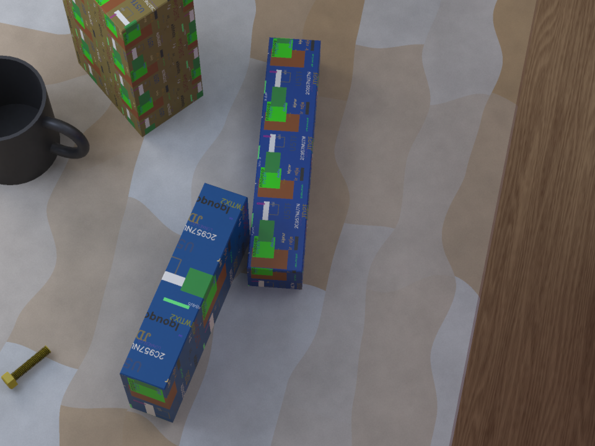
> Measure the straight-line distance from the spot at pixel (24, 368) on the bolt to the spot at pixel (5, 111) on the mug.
roughly 0.24 metres
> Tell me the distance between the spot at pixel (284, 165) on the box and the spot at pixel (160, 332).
Somewhere around 0.195 metres.
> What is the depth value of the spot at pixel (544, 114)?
About 1.963 metres from the camera.
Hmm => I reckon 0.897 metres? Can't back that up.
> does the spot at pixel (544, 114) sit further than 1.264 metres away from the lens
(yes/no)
yes
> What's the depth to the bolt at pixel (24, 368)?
It's about 1.153 metres away.
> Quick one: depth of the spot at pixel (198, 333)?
Around 1.122 metres.
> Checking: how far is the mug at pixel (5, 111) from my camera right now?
The mug at pixel (5, 111) sits about 1.257 metres away.
